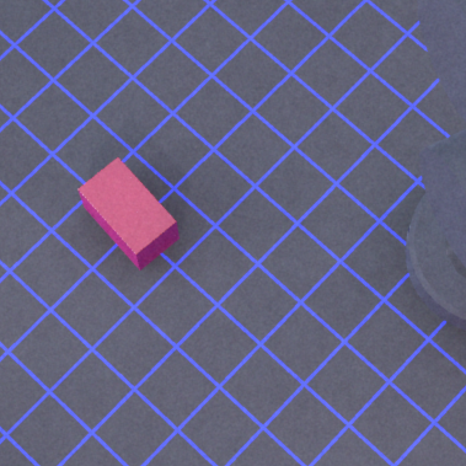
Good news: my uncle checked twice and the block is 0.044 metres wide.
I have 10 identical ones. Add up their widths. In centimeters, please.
That would be 44 centimeters.

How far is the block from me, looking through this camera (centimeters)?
That's 112.5 centimeters.

